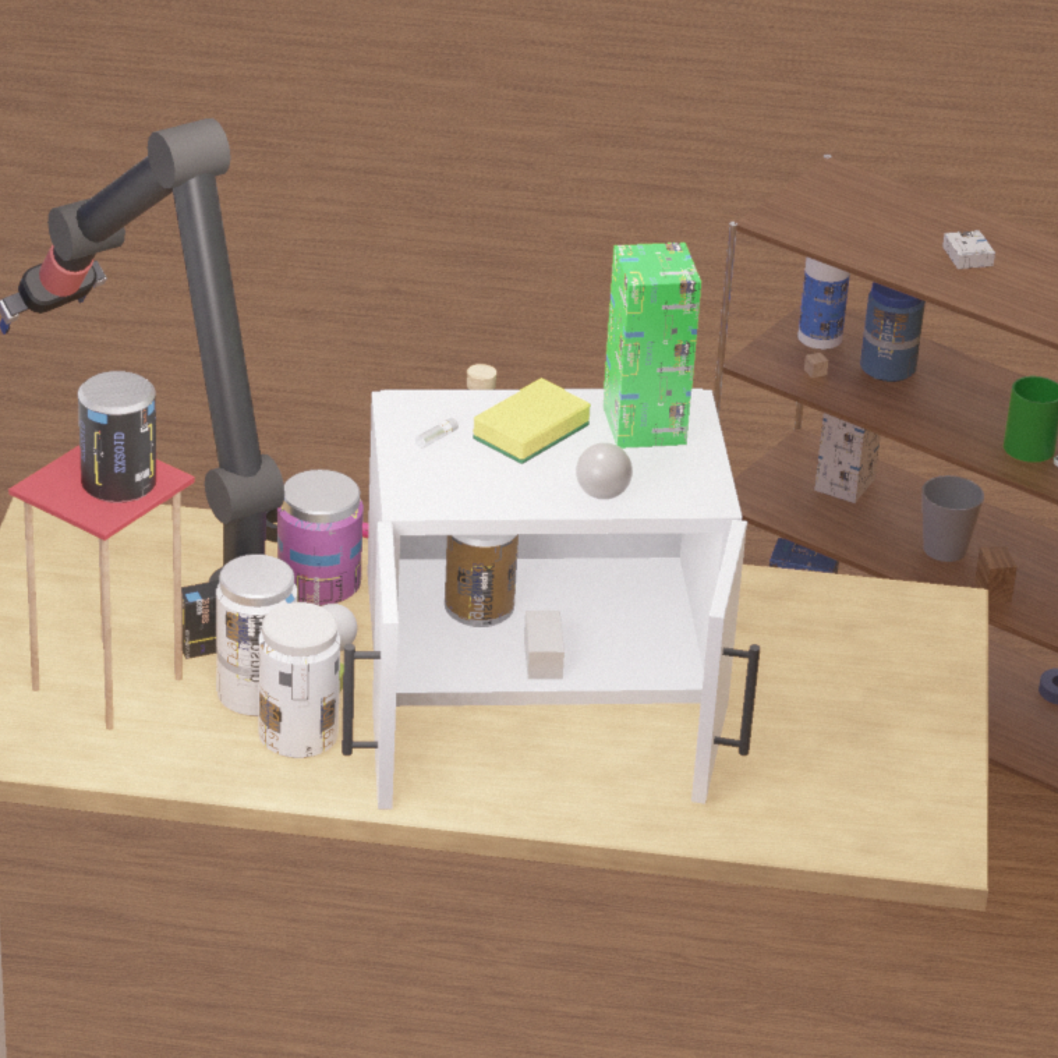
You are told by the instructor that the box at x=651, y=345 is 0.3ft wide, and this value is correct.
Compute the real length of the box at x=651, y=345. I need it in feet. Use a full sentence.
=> The longest visible dimension of the box at x=651, y=345 is 0.7ft.
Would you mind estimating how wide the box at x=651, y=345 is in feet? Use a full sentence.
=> Measured across, the box at x=651, y=345 comes to 0.3ft.
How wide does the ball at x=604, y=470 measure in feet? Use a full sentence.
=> For the ball at x=604, y=470, the width is 0.2ft.
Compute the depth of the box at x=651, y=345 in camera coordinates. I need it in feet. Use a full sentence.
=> The distance between the lens and the box at x=651, y=345 is 11.5ft.
